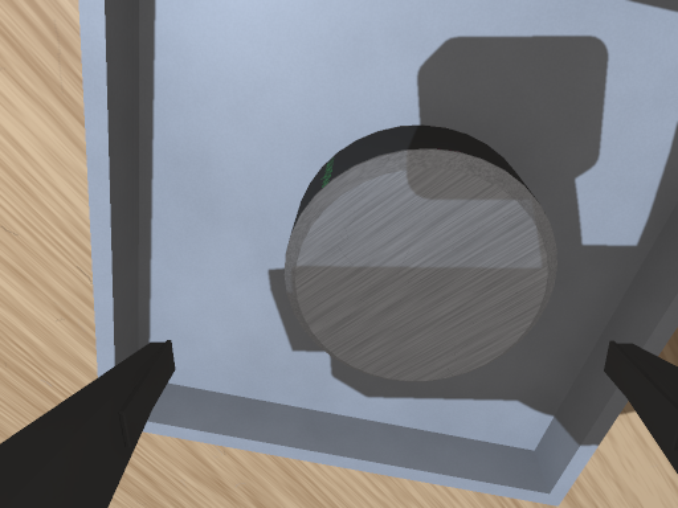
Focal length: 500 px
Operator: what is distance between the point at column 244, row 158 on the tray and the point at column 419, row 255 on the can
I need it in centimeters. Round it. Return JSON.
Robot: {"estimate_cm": 7}
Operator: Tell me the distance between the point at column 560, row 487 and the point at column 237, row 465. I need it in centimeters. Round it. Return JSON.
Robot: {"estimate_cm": 15}
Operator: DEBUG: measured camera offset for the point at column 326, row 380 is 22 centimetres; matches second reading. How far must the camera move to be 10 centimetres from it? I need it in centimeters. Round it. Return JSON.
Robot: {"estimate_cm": 12}
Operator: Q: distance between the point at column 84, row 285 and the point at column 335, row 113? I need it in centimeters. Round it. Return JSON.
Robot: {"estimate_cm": 13}
